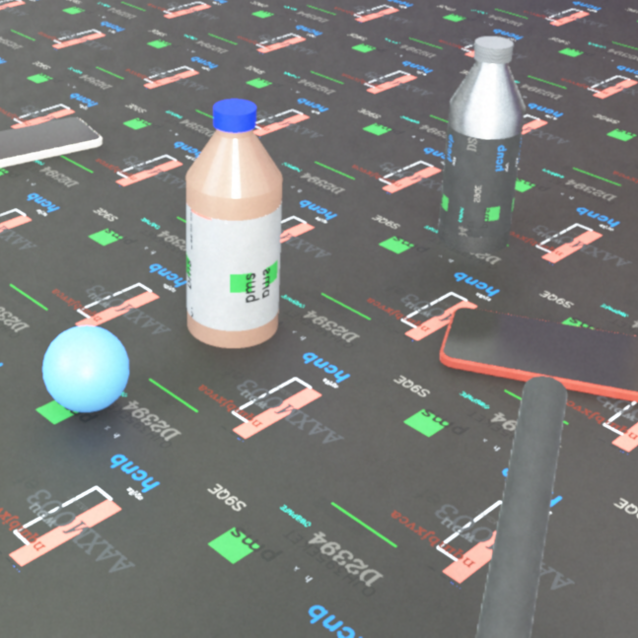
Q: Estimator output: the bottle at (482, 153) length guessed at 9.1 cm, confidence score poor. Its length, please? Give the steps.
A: Depth ≈ 100.8 cm
Edges: (470, 251), (495, 37)
Span in pixels = √((495 - 470)² + (251 - 37)²) = 215 px
Focal length ≈ 1230 px
Real span = depth · span in pixels / focal length = 100.8 · 215 / 1230 = 17.6 cm
